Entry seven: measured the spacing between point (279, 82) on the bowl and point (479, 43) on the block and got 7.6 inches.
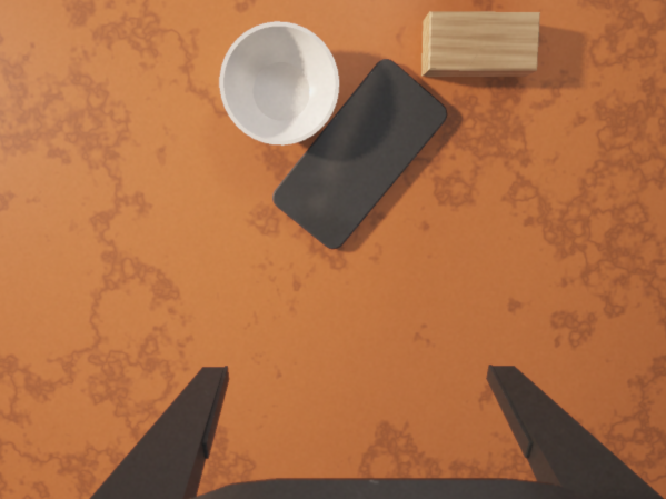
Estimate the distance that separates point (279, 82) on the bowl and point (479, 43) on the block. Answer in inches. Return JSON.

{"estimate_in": 7.6}

